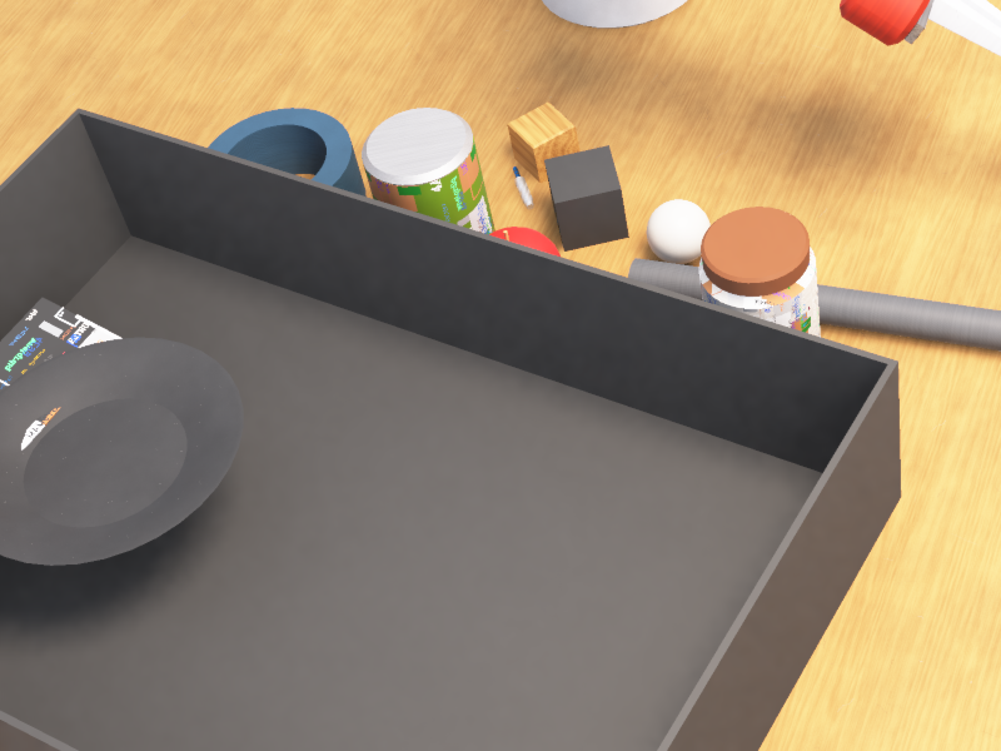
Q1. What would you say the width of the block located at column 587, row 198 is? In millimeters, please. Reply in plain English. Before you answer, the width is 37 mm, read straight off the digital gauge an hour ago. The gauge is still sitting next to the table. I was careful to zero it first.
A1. Measured across, the block located at column 587, row 198 comes to 37 mm.

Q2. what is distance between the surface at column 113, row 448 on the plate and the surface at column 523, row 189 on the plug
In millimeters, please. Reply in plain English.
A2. The Euclidean distance from the surface at column 113, row 448 on the plate to the surface at column 523, row 189 on the plug measures 282 mm.

